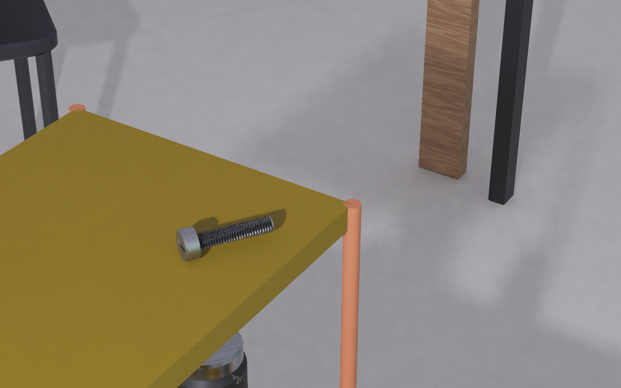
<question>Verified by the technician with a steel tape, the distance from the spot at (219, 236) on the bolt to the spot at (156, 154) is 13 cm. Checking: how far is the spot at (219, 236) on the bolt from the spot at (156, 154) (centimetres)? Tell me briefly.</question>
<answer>From what you told me, 13 cm.</answer>
